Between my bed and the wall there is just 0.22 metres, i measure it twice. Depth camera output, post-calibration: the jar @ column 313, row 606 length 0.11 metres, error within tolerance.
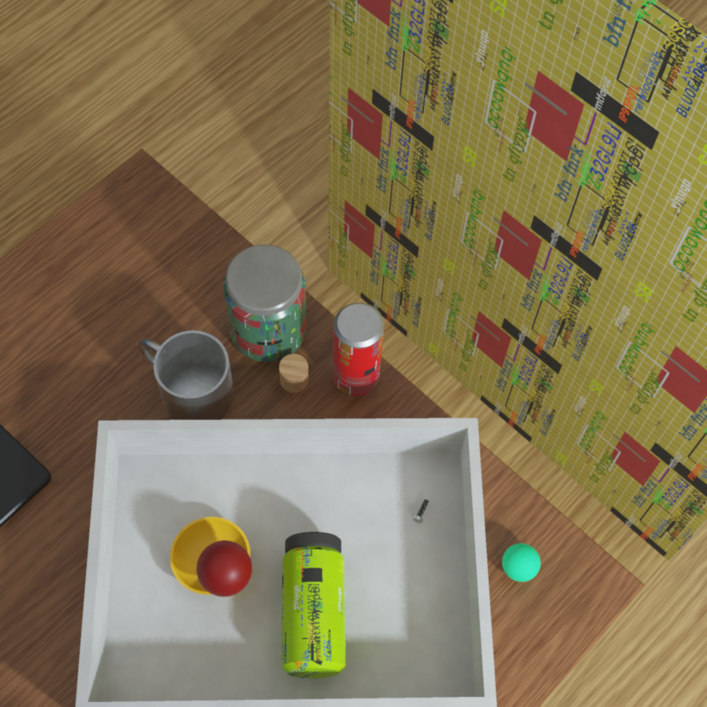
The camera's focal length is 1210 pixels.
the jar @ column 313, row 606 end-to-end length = 0.11 metres
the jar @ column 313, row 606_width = 0.05 metres
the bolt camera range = 1 metre
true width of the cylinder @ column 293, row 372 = 0.02 metres
